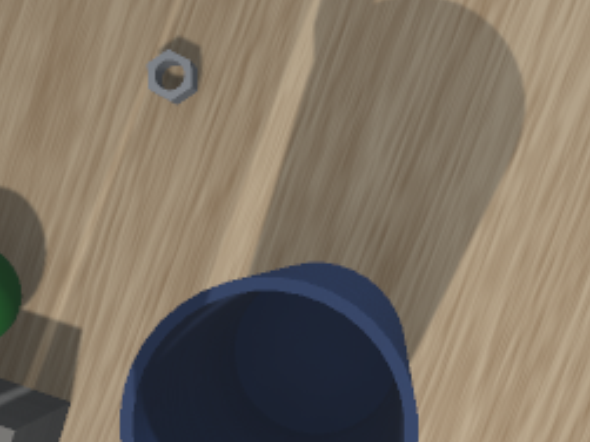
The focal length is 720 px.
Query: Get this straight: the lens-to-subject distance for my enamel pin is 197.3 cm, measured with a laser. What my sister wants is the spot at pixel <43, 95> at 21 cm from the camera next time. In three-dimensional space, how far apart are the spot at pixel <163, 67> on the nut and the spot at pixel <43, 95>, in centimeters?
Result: 4.8 cm
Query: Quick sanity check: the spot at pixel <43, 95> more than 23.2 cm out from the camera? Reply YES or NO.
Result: YES
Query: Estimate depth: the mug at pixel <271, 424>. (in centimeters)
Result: 25.9 cm
